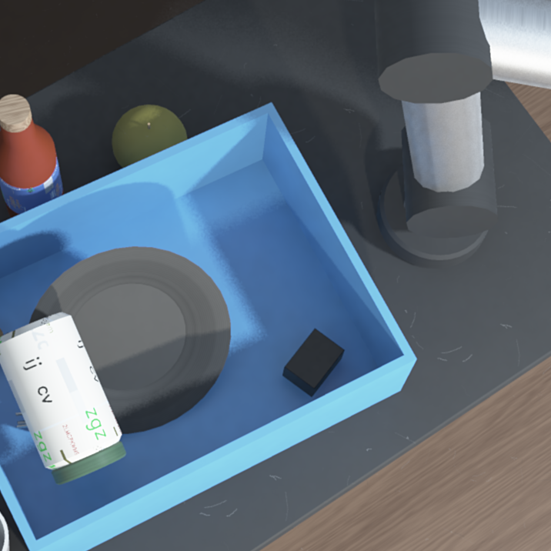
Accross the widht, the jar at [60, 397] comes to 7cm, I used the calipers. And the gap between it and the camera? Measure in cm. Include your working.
True size ≈ 7.0 cm, as given
Edge pixels: (22, 414), (98, 381)
Size in the image = sqrt((98 - 22)^2 + (414 - 381)^2) = 83 px
Focal length ≈ 1540 px
Depth = focal length * true size / size in the image = 1540 * 7.0 / 83 = 129.9 cm
